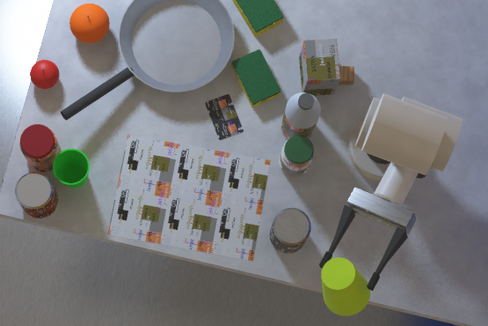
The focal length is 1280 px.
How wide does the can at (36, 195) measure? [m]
0.07 m.

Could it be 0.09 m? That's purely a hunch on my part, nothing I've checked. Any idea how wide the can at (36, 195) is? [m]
0.07 m.

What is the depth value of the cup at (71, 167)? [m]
2.6 m.

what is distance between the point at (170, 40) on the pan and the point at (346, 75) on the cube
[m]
0.37 m.

